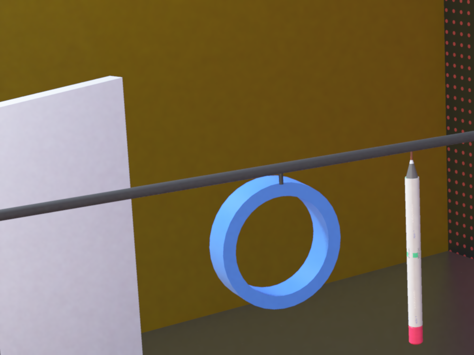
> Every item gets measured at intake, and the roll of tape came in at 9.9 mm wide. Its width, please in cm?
It looks closer to 9.9 cm, so I'd double-check that 9.9 mm.
